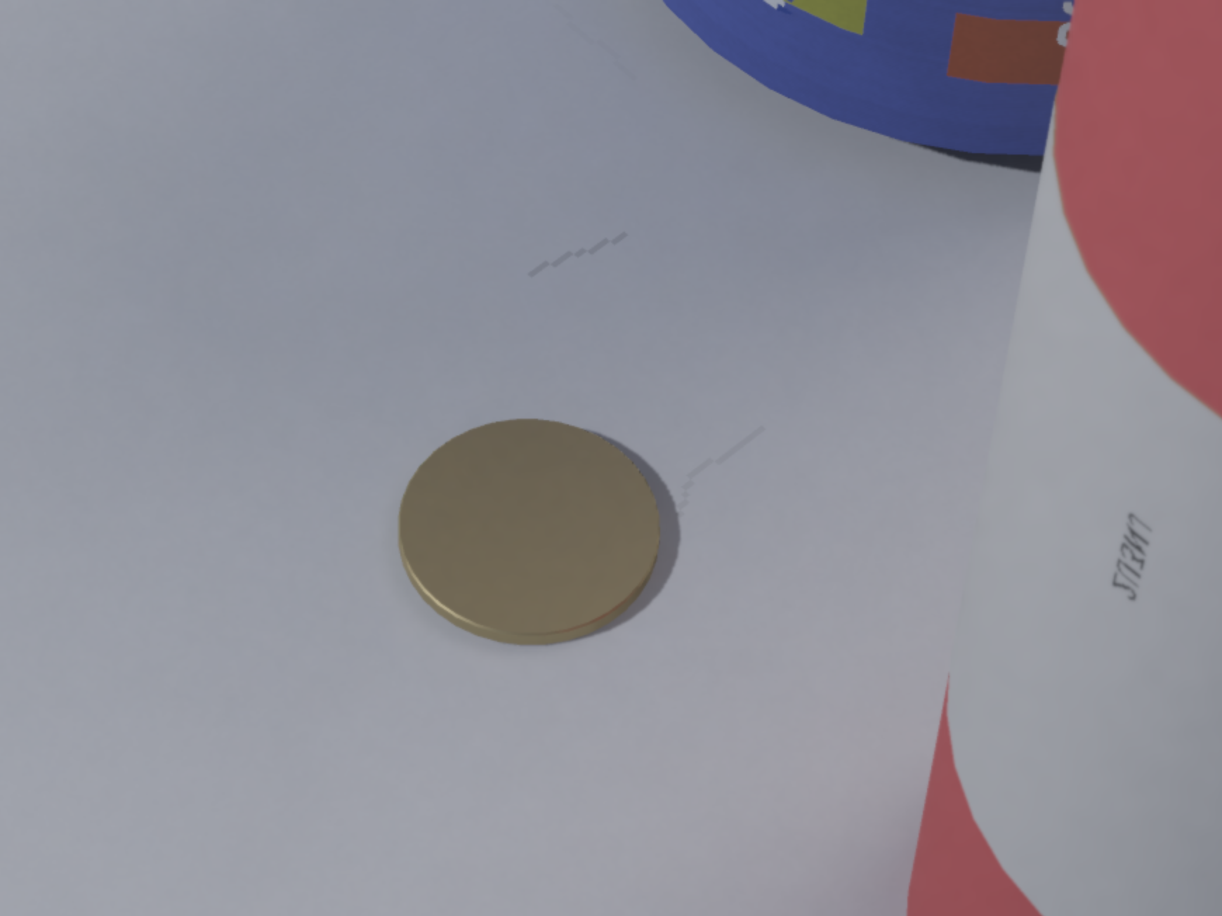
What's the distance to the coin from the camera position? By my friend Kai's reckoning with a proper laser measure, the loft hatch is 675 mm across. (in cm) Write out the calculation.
Real span ≈ 2.5 cm
Endpoints: (398, 531), (659, 531)
Span in the image = 659 - 398 = 261 px
Focal length ≈ 4540 px
Distance from the camera = focal length * real span / span in the image = 4540 * 2.5 / 261 = 43.5 cm
